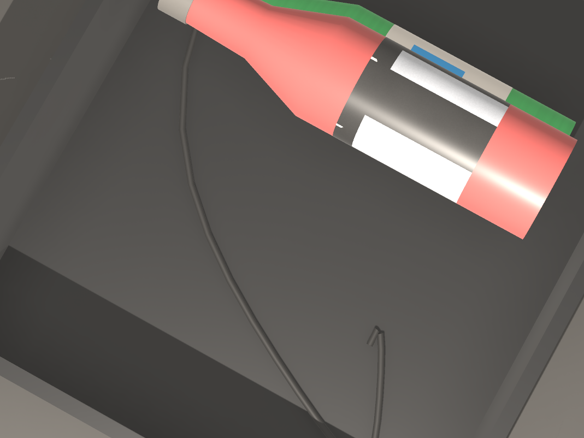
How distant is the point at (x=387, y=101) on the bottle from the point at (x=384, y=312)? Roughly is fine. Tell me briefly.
Estimated: 6 inches.
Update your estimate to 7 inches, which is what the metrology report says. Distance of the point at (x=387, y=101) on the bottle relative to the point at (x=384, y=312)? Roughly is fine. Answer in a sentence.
It comes to 7 inches.
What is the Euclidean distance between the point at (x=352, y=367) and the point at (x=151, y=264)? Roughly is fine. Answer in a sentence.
It comes to 6 inches.
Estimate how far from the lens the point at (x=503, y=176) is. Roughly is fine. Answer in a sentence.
That's 50 inches.
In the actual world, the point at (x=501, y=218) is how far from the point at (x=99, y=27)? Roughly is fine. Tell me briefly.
Straight line: 11 inches.
